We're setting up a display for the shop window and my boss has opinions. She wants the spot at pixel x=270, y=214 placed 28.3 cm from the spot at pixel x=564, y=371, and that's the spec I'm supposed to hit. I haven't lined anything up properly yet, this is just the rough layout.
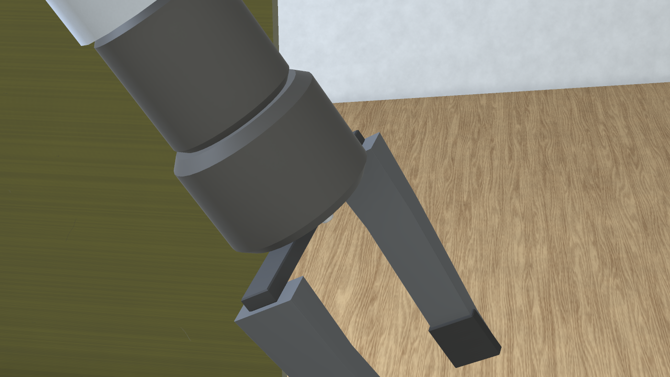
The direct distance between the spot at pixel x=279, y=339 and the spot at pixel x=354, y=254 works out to 228.5 cm.
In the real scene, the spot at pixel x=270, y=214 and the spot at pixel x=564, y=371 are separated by 187.1 cm, point to point.
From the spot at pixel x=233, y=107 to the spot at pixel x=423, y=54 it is 346 cm.
